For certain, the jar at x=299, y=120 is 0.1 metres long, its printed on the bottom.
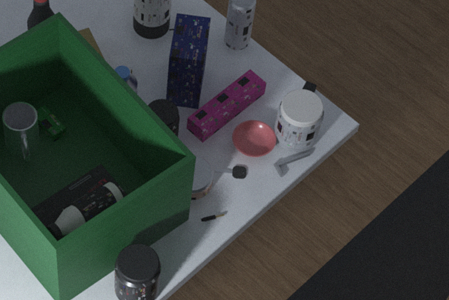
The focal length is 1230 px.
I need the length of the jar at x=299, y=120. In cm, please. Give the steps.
Physical size: about 10.0 cm (given)
There's nothing to calculate: the length is 10.0 cm.
